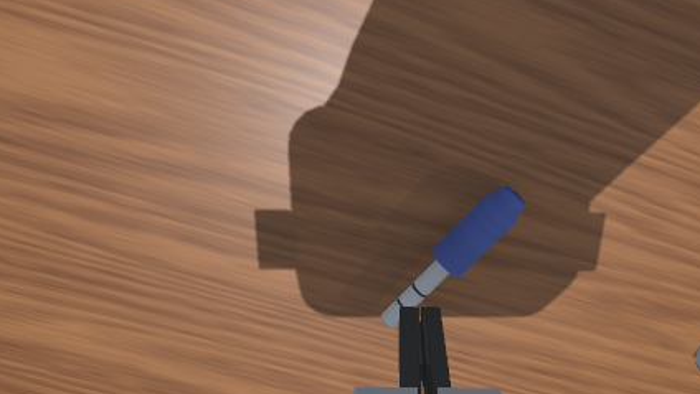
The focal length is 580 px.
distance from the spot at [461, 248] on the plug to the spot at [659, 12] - 9 centimetres
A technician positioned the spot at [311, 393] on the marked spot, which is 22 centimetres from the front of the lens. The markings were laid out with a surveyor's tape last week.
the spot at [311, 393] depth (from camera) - 22 centimetres
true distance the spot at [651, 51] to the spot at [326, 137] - 10.2 centimetres
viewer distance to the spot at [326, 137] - 18.2 centimetres
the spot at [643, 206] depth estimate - 18.5 centimetres
